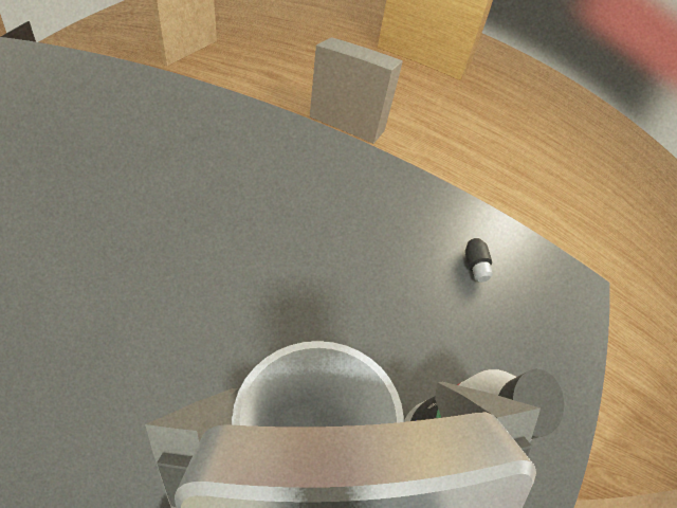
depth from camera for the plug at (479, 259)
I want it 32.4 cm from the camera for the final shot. about 28.3 cm
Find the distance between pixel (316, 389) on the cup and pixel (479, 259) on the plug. about 18 cm
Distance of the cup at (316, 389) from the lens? about 18.6 cm
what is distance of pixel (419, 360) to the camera about 24.6 cm
